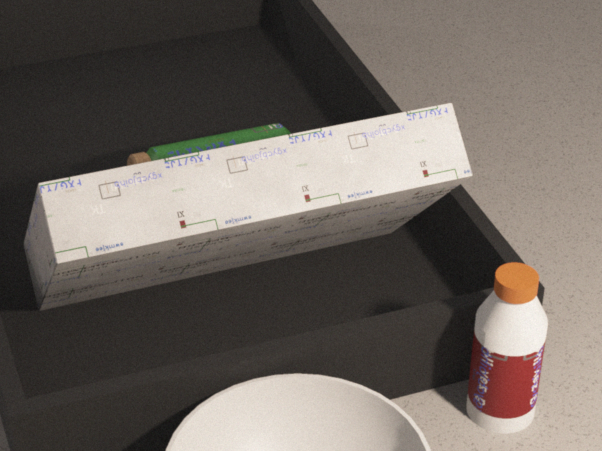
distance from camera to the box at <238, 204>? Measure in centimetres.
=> 97.2 centimetres
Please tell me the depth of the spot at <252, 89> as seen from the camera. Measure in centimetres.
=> 140.3 centimetres
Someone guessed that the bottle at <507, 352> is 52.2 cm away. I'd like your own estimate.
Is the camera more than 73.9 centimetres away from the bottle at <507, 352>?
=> yes
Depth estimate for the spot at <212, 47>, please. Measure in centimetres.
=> 147.1 centimetres
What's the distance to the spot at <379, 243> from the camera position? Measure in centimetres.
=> 119.7 centimetres
